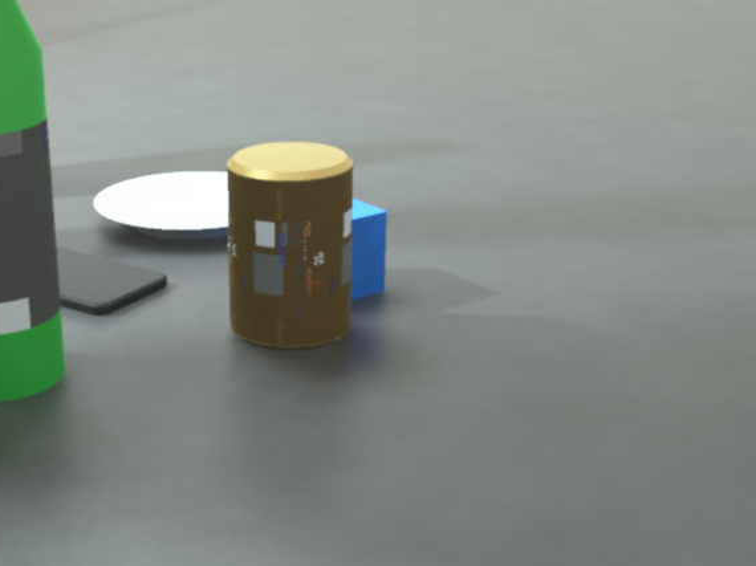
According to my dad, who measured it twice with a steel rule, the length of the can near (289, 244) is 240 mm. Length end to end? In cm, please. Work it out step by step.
Real size ≈ 24.0 cm (from the question)
So the length is 24.0 cm.
